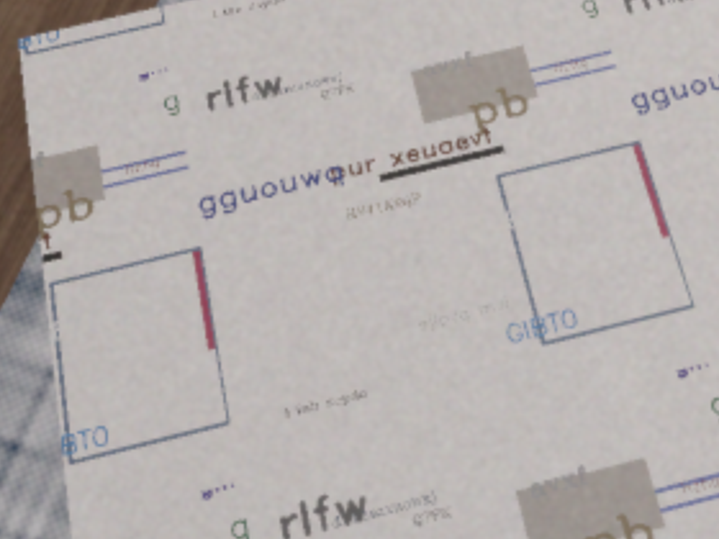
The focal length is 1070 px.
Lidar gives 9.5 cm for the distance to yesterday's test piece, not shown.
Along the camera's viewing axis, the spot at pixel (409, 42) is 22.6 cm out.
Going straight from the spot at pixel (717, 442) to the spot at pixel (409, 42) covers 10.4 cm.
